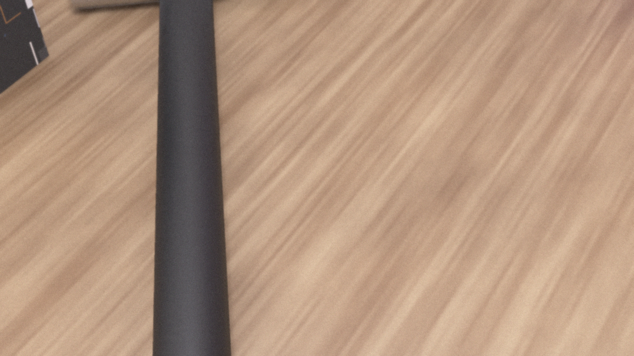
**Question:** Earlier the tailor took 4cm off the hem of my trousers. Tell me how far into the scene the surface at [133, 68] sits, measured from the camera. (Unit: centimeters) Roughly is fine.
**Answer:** 40

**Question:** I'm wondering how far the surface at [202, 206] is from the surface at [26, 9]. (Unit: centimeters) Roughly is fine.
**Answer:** 14

